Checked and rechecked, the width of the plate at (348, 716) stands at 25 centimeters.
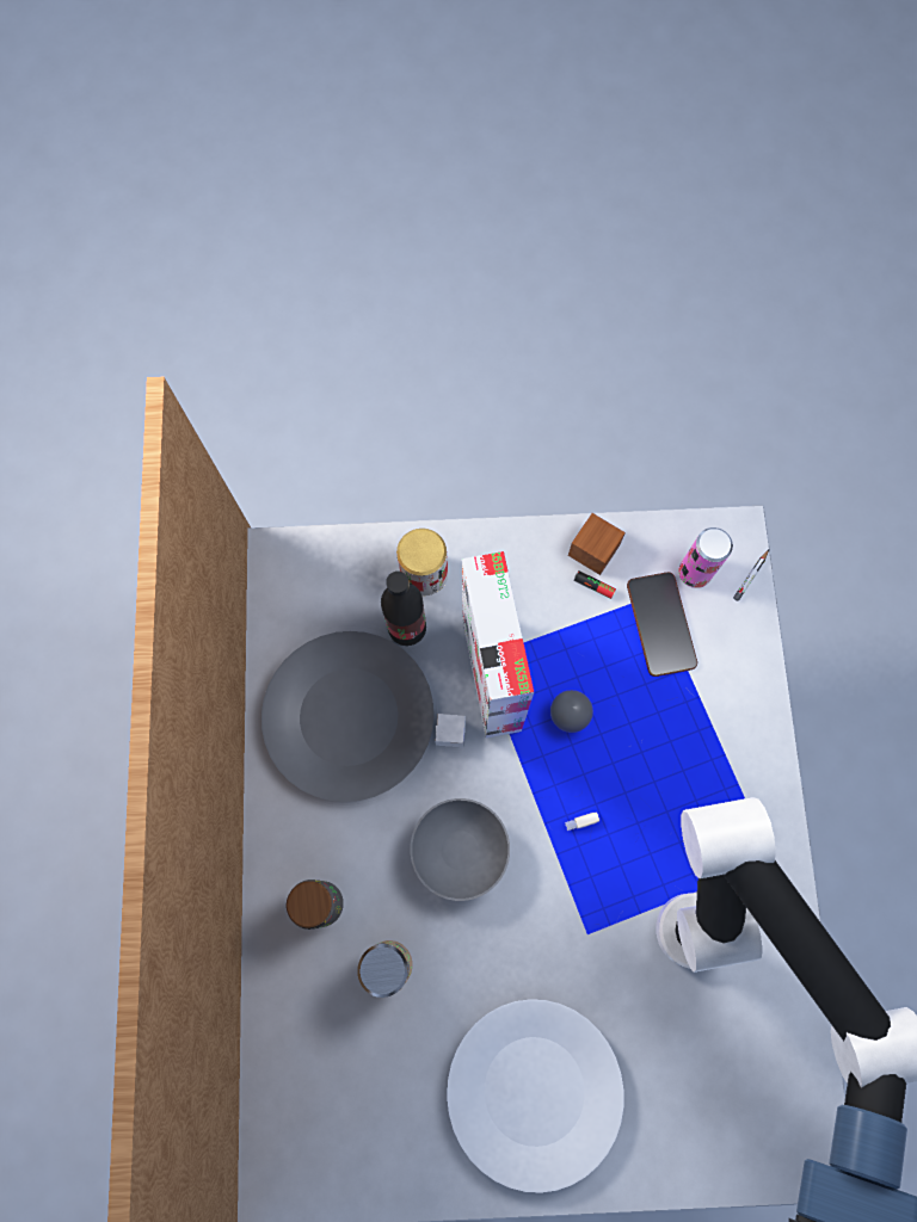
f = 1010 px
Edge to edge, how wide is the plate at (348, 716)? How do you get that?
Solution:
Actual size ≈ 25.0 cm, as given
Answer: 25.0 cm
